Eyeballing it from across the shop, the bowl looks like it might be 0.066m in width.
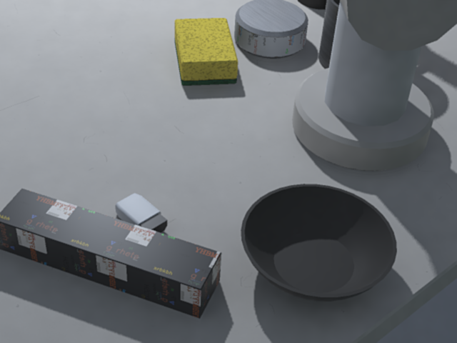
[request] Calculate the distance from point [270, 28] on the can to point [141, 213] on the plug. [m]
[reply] 0.308
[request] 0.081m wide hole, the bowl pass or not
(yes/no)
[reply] no
